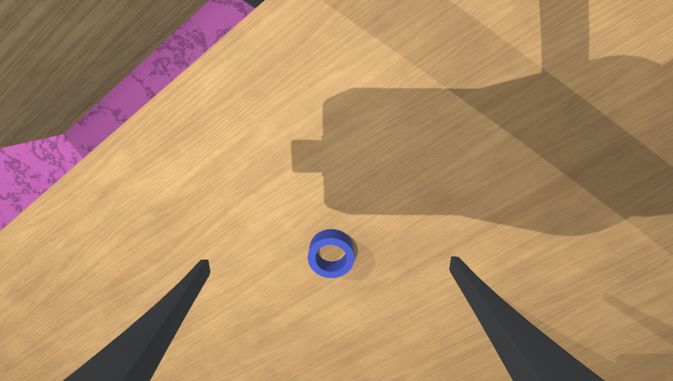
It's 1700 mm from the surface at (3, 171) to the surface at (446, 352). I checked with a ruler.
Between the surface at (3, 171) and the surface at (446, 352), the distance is 1700 mm.
